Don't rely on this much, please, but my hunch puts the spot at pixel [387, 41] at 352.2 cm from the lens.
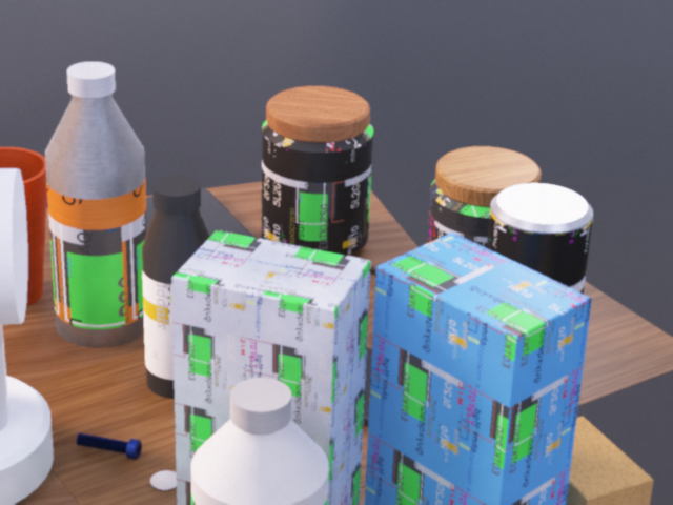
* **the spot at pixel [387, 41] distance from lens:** 369.8 cm.
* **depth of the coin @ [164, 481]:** 91.5 cm.
